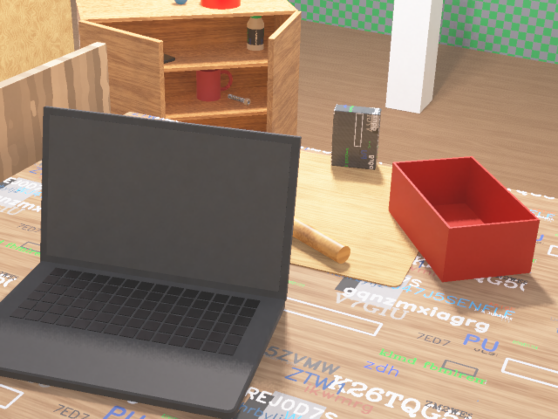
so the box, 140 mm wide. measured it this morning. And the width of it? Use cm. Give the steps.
Physical span = 14.0 cm (your figure)
So the width is 14.0 cm.
